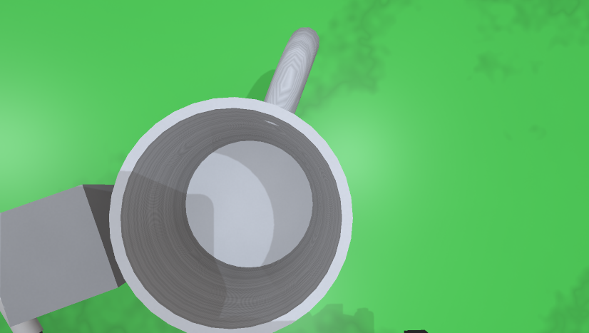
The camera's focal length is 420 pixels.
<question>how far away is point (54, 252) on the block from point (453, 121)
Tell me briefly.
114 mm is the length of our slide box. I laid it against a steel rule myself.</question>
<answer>Just about 185 mm.</answer>
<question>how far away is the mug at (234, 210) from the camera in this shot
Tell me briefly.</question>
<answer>Approximately 197 mm.</answer>
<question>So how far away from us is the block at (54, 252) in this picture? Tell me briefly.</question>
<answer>About 156 mm.</answer>
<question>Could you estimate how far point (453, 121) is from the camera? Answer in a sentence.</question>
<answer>The depth is 209 mm.</answer>
